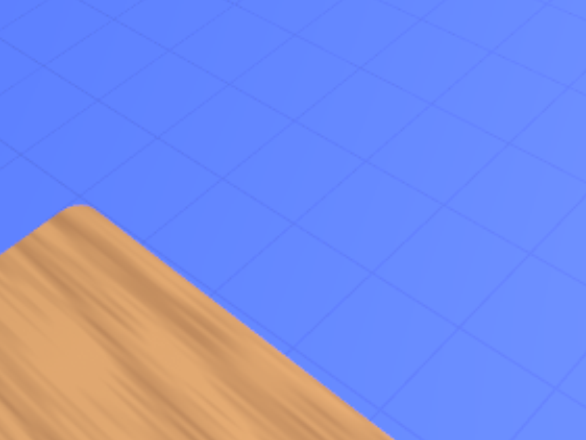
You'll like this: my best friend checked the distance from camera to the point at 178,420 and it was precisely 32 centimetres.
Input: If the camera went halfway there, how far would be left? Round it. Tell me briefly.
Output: Going by the figure you gave, it's 16 centimetres.
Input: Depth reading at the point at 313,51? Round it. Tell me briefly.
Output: 44 centimetres from the camera.
